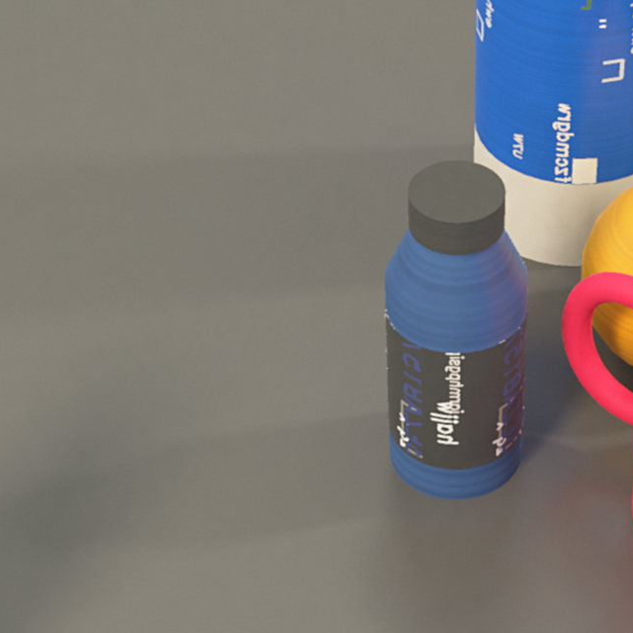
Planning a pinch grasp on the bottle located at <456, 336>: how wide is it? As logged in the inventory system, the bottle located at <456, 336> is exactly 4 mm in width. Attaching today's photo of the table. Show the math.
4 mm can't be right, so I'll go by the picture.
Depth ~ 65.1 cm
Edges: (386, 329), (526, 329)
Apparent size = 526 - 386 = 140 px
Focal length ~ 2040 px
Physical size = depth * apparent size / focal length = 65.1 * 140 / 2040 = 4.5 cm
